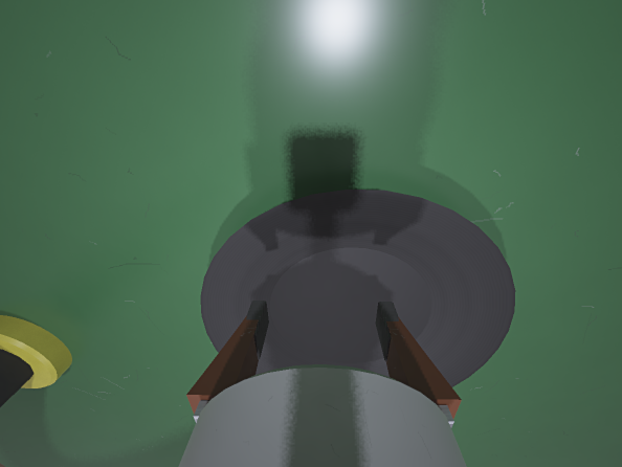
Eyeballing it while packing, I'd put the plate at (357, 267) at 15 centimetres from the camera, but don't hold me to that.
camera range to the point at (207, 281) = 18 centimetres
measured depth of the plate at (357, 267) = 18 centimetres
